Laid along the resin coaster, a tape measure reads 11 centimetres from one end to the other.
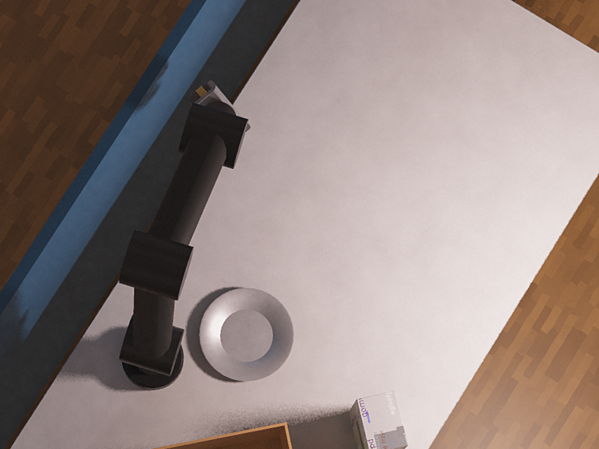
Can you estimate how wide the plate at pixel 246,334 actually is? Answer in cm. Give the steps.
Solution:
Depth ≈ 386.7 cm
Endpoints: (213, 367), (279, 301)
Size in the image = √((279 - 213)² + (367 - 301)²) = 93 px
Focal length ≈ 2320 px
Actual size = depth × size in the image / focal length = 386.7 × 93 / 2320 = 15.5 cm
